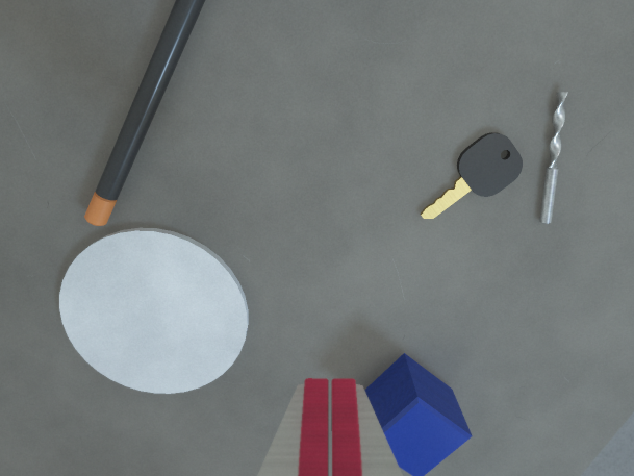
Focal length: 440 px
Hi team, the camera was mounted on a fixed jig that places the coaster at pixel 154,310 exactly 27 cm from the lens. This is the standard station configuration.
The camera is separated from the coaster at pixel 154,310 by 27 cm.
